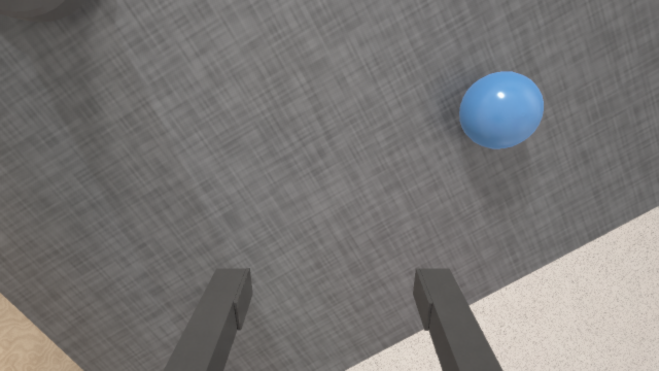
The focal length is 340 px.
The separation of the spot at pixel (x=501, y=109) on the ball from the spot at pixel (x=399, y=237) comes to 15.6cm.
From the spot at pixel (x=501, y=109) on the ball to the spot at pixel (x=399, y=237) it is 15.6cm.
